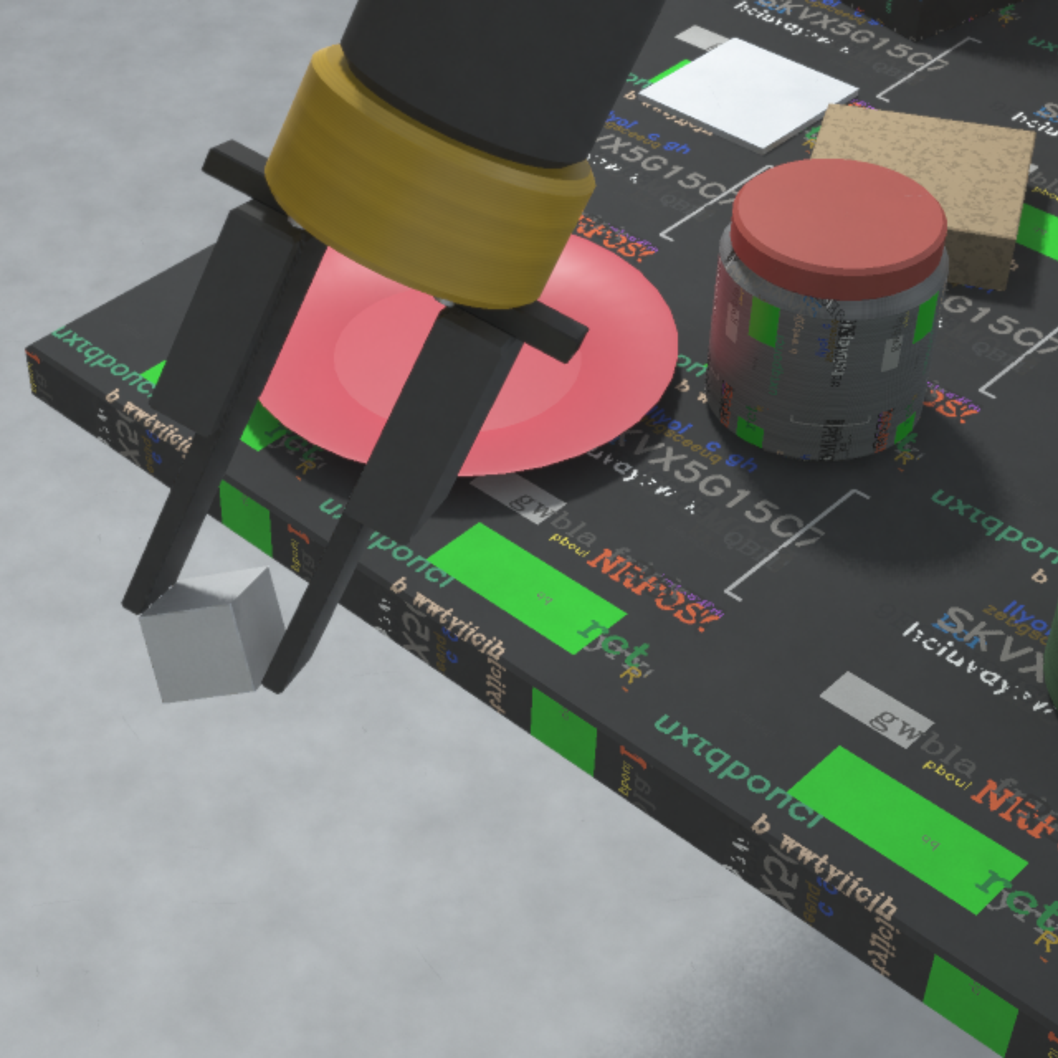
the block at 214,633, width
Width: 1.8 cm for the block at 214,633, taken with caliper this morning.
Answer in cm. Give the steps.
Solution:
Physical span = 1.8 cm (from the question)
No estimate is needed, so the answer is 1.8 cm.
